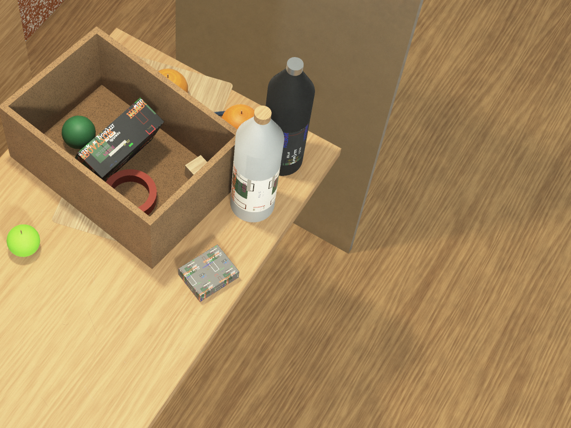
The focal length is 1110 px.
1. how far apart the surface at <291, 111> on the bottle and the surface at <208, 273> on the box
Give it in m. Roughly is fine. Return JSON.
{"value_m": 0.3}
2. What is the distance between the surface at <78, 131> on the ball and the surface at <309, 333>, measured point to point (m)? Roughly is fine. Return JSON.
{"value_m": 1.1}
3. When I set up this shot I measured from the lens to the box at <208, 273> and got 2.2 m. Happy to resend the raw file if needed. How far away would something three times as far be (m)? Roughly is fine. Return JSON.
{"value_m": 6.6}
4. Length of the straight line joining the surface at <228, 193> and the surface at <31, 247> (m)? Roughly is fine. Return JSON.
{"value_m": 0.4}
